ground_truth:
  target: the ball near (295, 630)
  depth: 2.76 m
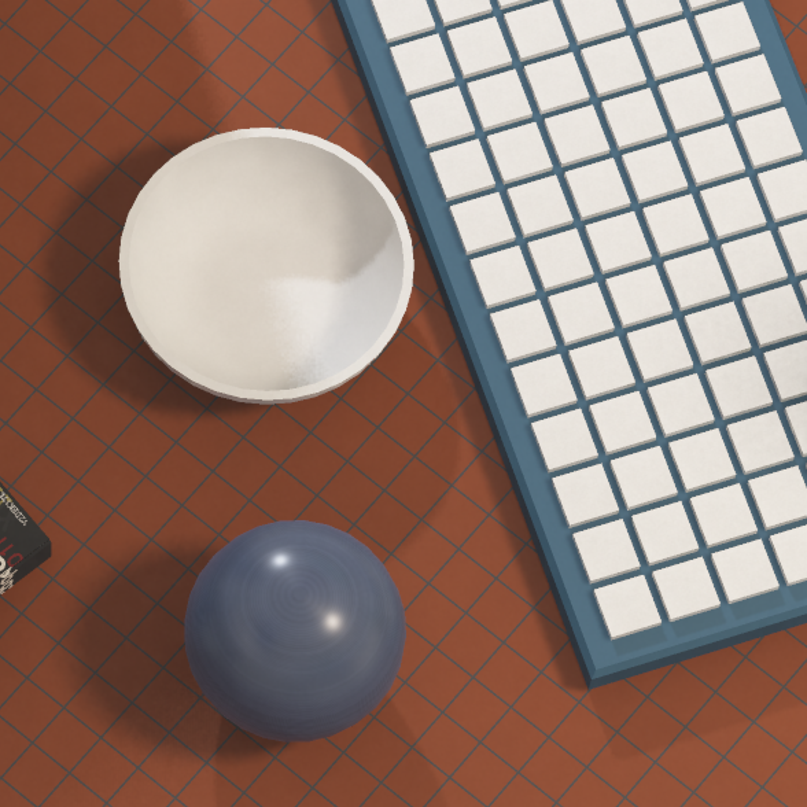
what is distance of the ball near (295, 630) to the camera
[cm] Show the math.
Depth ≈ 276.0 cm (given)
No estimate is needed, so the answer is 276.0 cm.
